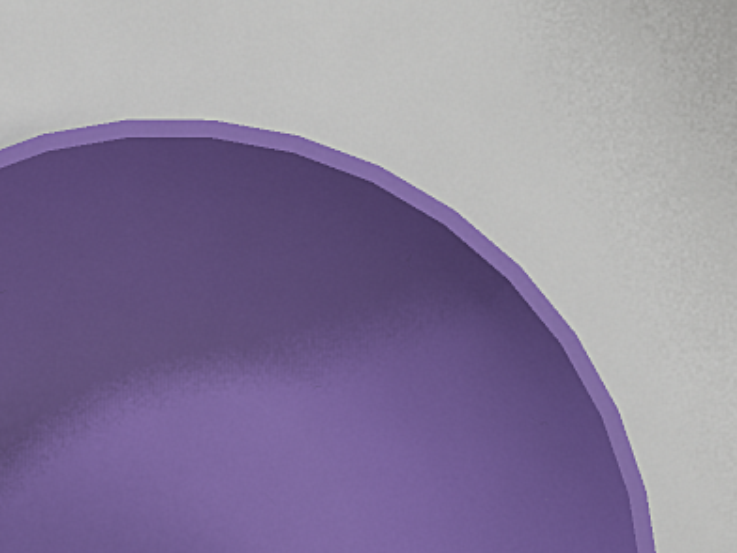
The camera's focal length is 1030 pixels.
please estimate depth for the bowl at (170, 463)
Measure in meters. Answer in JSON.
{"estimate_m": 0.21}
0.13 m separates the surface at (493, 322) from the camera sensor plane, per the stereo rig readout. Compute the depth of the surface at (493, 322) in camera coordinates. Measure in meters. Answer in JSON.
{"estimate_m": 0.13}
